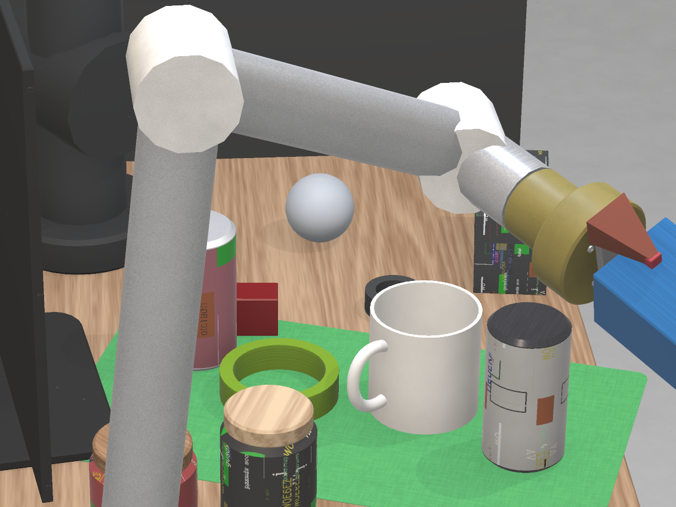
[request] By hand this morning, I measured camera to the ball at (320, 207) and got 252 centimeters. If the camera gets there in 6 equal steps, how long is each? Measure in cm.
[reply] 42 centimeters
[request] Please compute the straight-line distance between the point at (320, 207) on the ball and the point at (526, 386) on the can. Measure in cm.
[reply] ~39 centimeters
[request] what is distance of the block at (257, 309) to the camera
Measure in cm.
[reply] ~240 centimeters
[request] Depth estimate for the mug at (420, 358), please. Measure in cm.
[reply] ~225 centimeters
